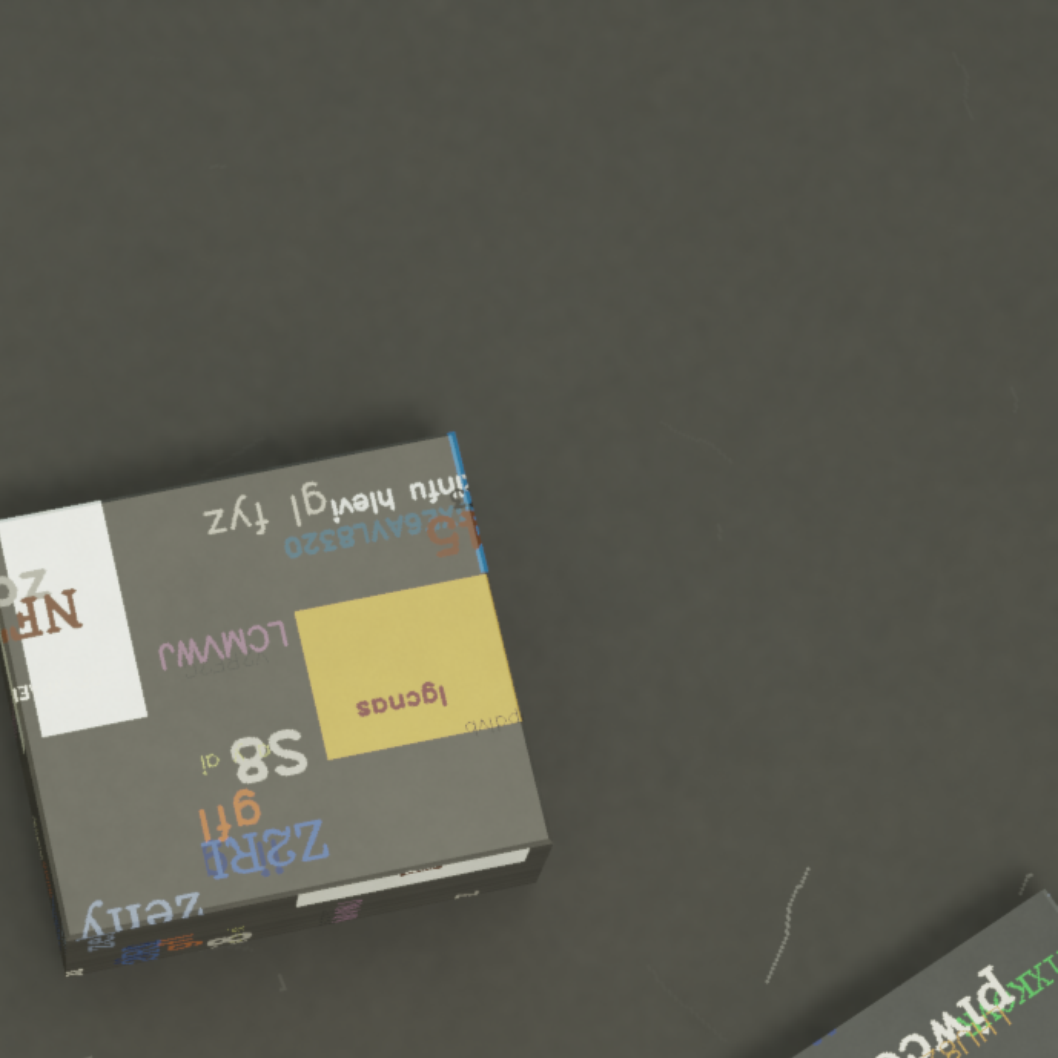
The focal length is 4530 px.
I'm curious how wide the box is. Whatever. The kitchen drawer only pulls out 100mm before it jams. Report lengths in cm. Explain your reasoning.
Distance from the camera ≈ 76.1 cm
Opposite edges: (18, 751), (508, 652)
Apparent span = √((508 − 18)² + (751 − 652)²) = 500 px
Physical span = distance from the camera × apparent span ÷ focal length = 76.1 × 500 ÷ 4530 = 8.4 cm
